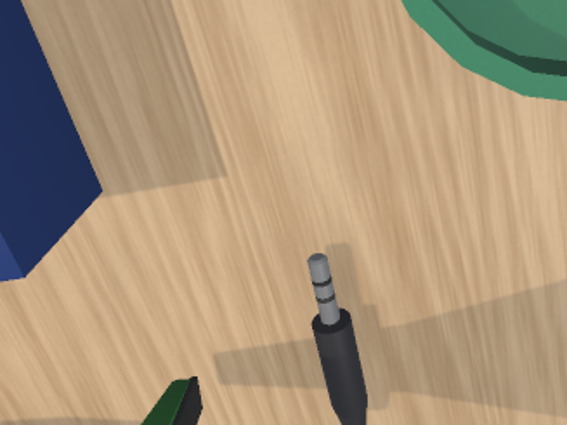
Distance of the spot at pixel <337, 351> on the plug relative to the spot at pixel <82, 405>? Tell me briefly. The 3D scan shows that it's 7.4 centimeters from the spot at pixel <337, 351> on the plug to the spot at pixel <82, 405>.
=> 7.4 centimeters
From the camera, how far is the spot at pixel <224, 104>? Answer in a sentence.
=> The camera is 12.5 centimeters from the spot at pixel <224, 104>.
